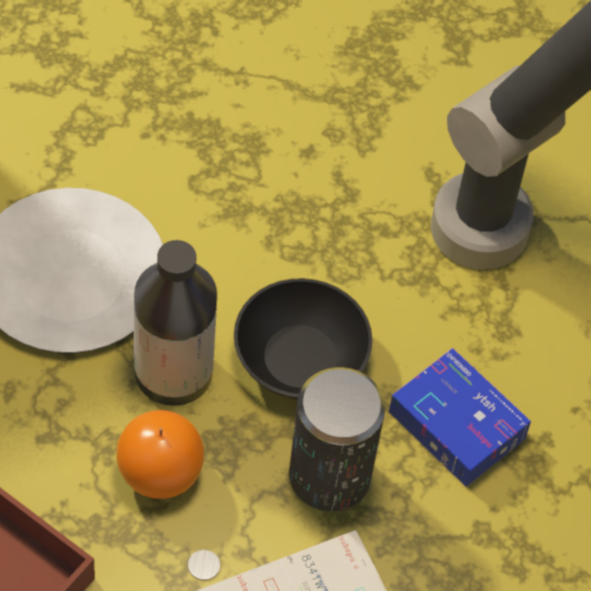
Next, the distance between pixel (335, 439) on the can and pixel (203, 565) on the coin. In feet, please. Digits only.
0.5
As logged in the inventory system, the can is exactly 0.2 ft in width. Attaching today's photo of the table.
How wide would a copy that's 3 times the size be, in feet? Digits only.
0.6
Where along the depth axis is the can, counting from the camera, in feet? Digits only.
5
